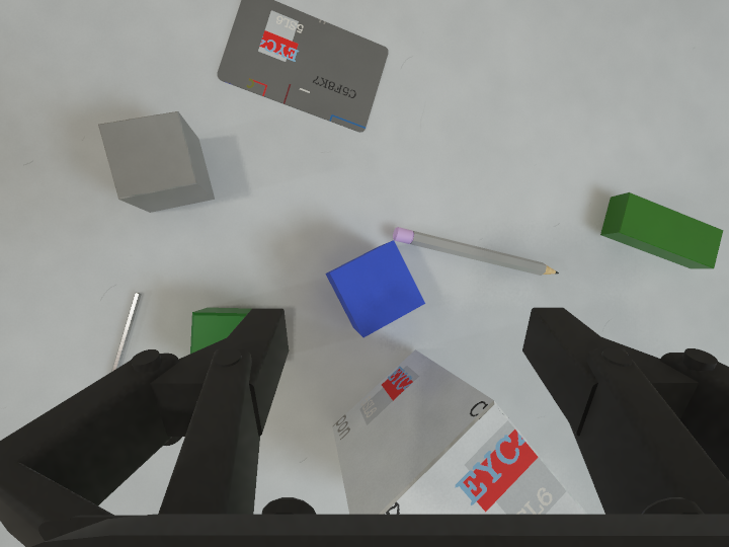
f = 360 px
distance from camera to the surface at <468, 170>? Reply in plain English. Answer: Measured from the camera, the surface at <468, 170> is 9 in away.
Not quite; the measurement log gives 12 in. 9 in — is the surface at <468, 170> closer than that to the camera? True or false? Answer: False.
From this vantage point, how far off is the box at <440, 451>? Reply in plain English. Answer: The camera sees the box at <440, 451> at a depth of 7 in.
